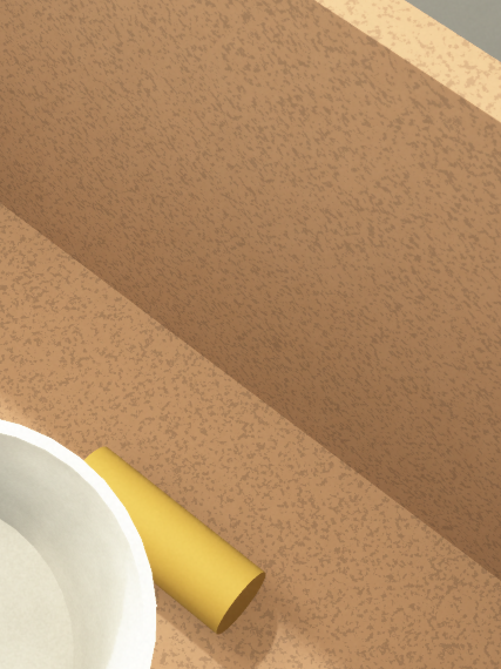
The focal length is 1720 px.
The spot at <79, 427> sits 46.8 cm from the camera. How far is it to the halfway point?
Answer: 23.4 cm.
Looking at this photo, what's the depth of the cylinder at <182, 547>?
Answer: About 43.2 cm.
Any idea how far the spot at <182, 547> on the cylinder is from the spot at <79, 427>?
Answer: About 5.4 cm.
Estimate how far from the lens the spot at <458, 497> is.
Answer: About 43.4 cm.
